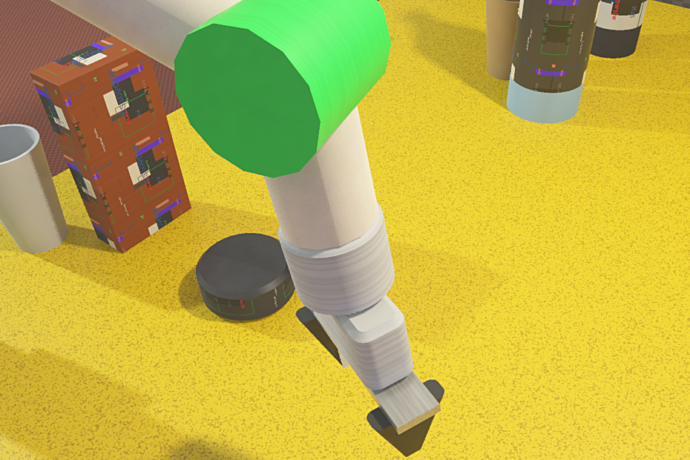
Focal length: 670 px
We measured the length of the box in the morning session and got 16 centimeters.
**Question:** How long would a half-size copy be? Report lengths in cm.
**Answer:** 8 centimeters

